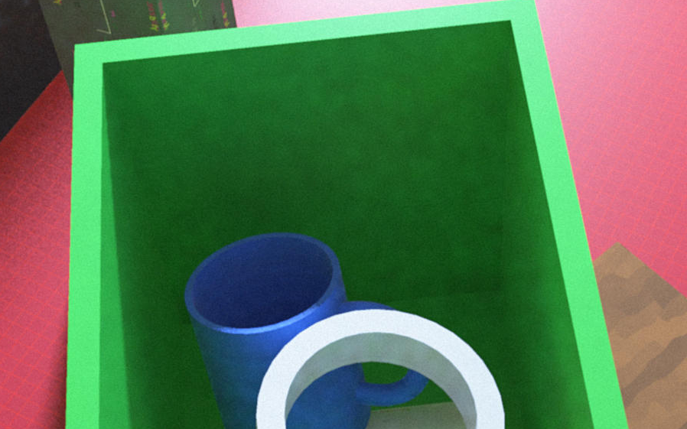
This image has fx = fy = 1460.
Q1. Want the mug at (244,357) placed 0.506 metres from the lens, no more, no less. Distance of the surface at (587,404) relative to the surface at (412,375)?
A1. 0.12 metres.

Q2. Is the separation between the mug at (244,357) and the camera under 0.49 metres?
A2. No.

